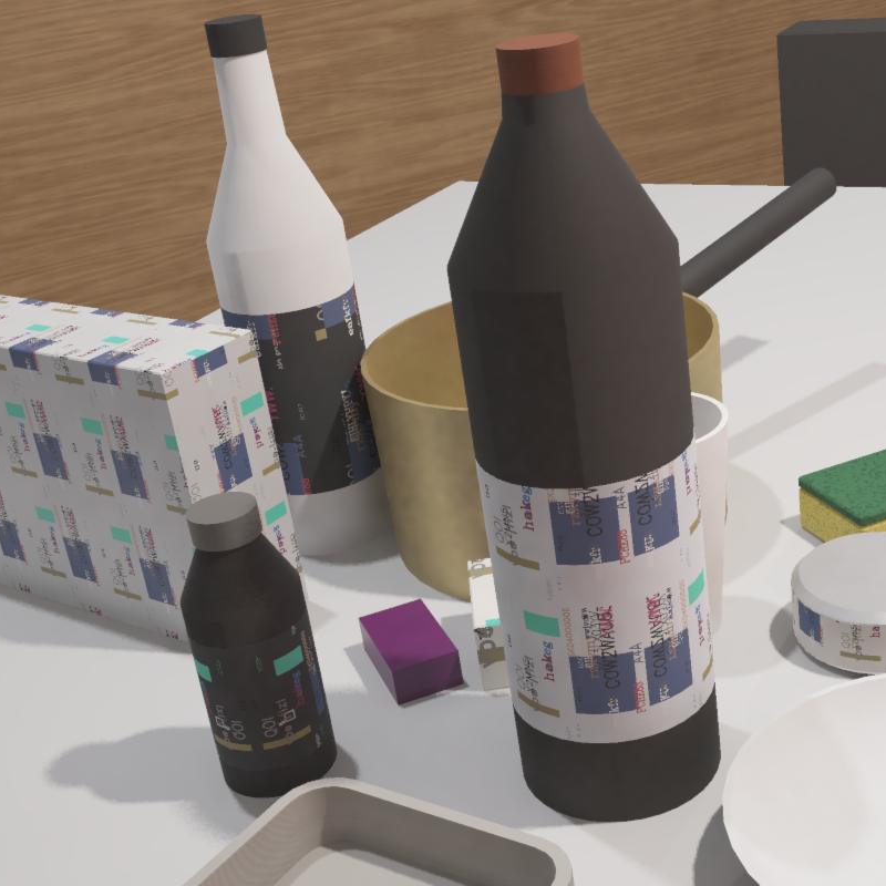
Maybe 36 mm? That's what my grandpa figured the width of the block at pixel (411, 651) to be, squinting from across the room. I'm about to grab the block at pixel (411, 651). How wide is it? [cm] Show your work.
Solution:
Depth ≈ 71.3 cm
Endpoints: (374, 663), (448, 638)
Size in the image = √((448 − 374)² + (663 − 638)²) = 78 px
Focal length ≈ 1460 px
Physical size = depth × size in the image ÷ focal length = 71.3 × 78 ÷ 1460 = 3.8 cm
